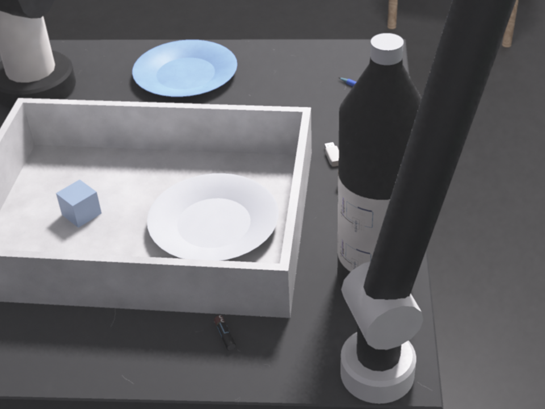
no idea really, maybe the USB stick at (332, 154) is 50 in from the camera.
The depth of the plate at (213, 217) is 42.3 in.
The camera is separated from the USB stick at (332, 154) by 45.5 in.
